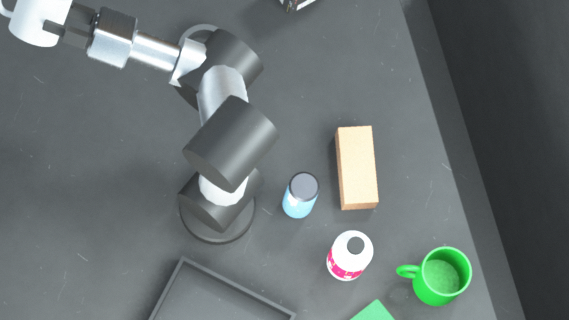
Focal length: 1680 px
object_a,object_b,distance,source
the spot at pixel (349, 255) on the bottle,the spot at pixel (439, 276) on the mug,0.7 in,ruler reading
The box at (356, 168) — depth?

9.6ft

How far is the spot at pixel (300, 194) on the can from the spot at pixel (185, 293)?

0.9ft

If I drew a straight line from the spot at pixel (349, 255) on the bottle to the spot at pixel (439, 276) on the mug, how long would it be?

About 0.7ft, going by the photo. Is 0.7 in a typo?

